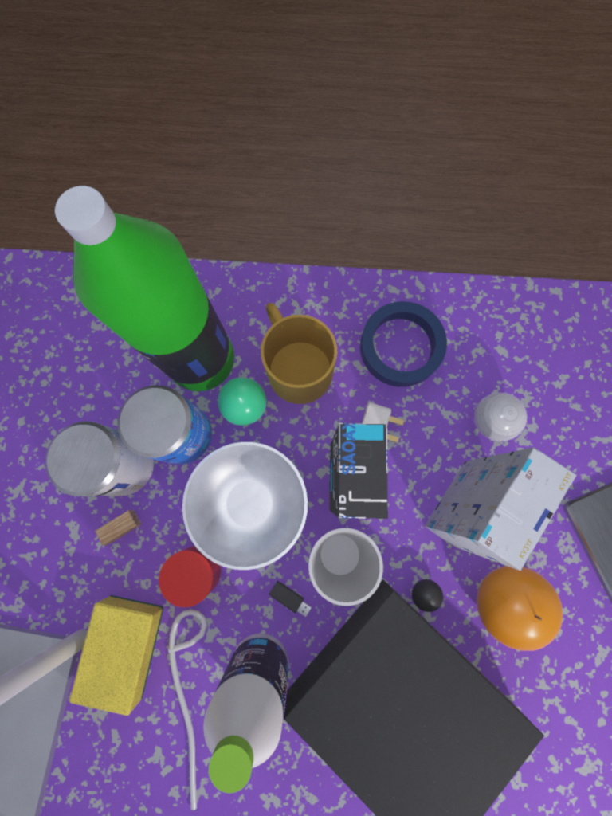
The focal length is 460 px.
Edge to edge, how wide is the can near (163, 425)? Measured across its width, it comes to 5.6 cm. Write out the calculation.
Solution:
Real size ≈ 5.6 cm, as given
Answer: 5.6 cm
